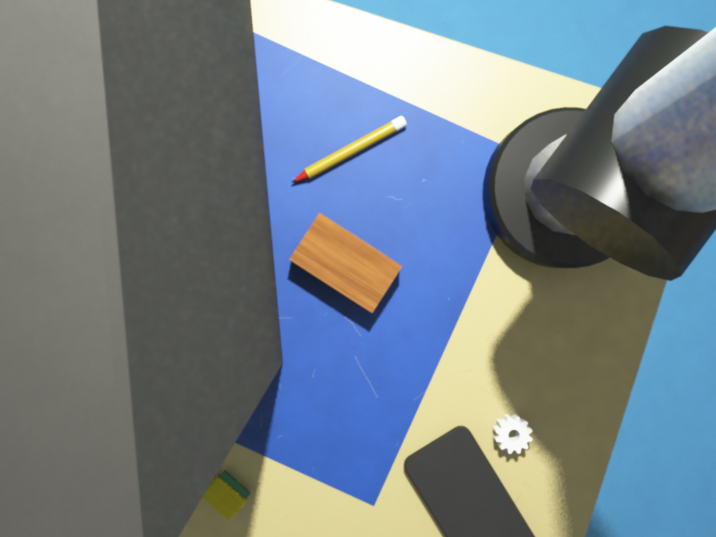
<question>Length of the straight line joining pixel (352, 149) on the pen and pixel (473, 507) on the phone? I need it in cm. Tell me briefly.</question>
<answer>Around 33.9 cm, point to point.</answer>
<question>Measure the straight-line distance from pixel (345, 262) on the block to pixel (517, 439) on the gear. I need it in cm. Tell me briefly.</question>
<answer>About 22 cm.</answer>
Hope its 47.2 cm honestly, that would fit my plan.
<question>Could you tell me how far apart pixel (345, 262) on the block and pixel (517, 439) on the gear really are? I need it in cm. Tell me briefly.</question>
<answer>Approximately 22 cm.</answer>
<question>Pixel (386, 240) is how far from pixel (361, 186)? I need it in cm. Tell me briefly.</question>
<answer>I get 5.4 cm.</answer>
